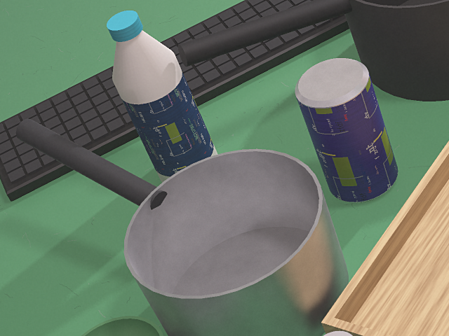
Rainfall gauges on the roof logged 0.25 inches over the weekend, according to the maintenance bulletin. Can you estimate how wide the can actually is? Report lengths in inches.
Just about 2.5 inches.
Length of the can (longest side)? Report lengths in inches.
Maybe 5.2 inches.
